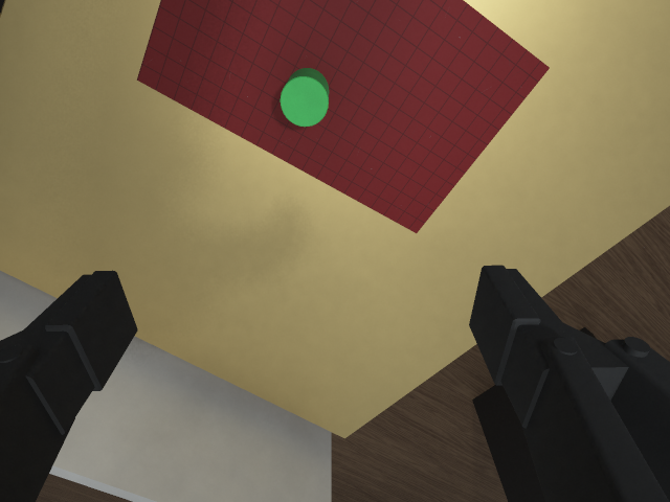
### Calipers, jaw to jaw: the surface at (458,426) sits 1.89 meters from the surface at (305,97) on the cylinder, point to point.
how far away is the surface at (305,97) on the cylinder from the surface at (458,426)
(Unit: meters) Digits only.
1.89

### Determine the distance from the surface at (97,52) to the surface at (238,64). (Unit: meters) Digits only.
0.142

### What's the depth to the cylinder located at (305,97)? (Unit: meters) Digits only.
0.367

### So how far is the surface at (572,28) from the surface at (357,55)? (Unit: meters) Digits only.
0.214

